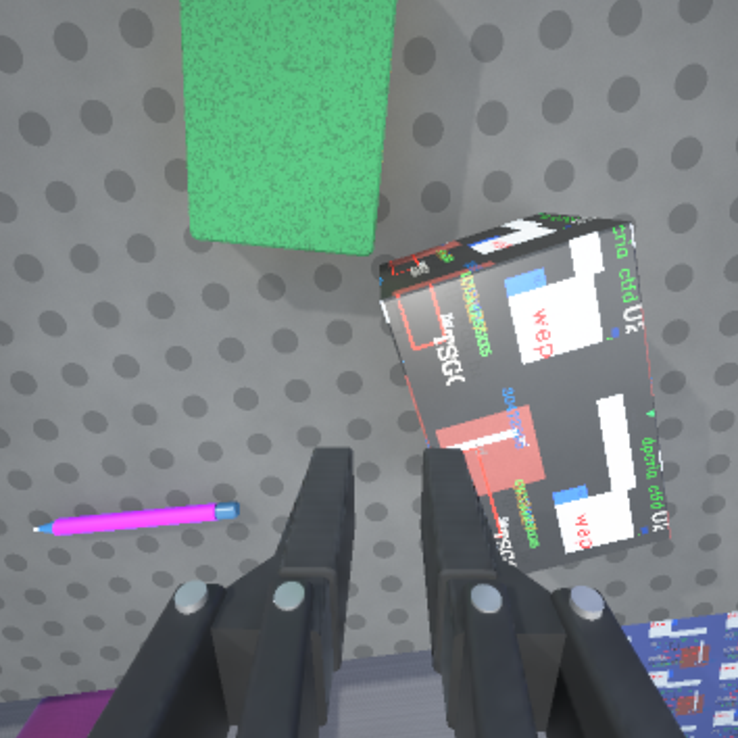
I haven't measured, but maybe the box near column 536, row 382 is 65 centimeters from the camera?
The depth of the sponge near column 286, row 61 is 14.3 centimeters.
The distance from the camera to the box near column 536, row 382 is 13.6 centimeters.
